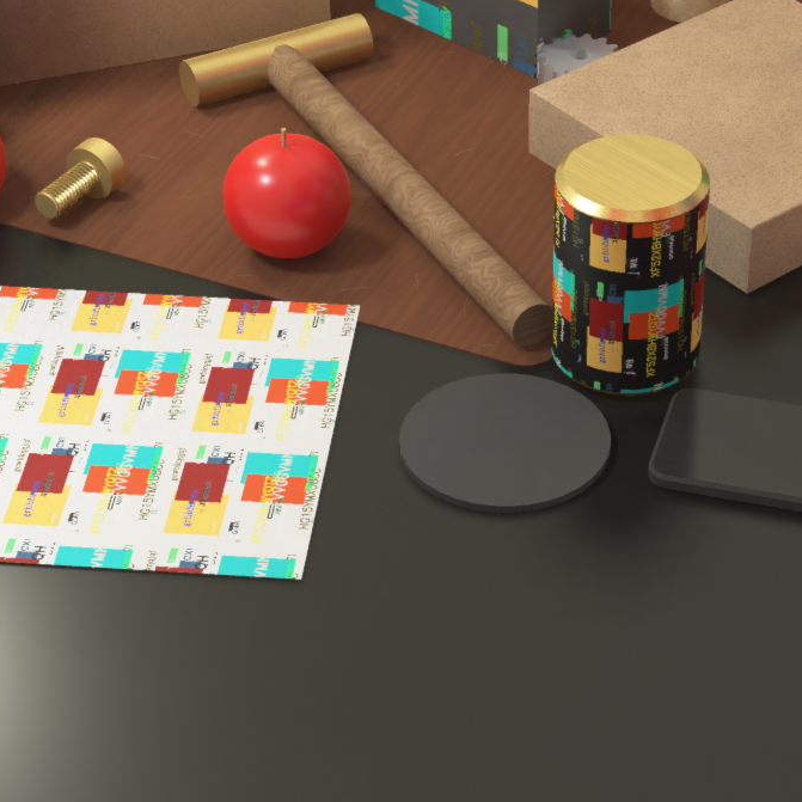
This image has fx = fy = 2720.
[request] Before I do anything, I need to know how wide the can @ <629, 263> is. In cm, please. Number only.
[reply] 7
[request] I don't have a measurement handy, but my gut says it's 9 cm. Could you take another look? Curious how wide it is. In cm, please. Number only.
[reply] 7
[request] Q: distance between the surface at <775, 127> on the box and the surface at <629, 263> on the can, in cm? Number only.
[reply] 21
